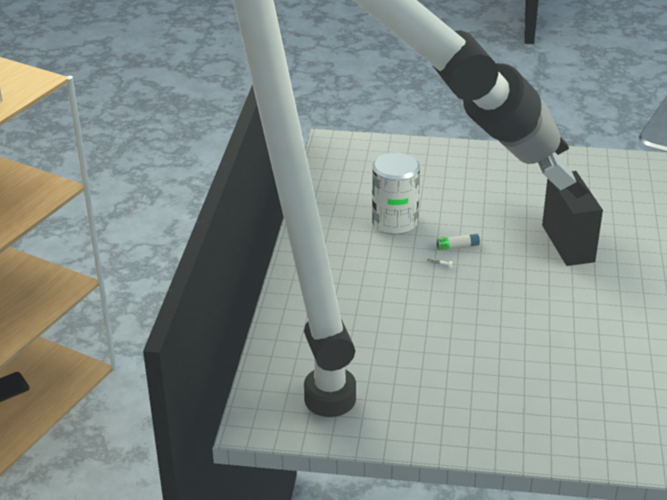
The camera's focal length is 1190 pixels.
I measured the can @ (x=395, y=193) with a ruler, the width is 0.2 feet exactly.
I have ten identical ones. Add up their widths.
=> 2 feet
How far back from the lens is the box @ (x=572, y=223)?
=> 4.9 feet
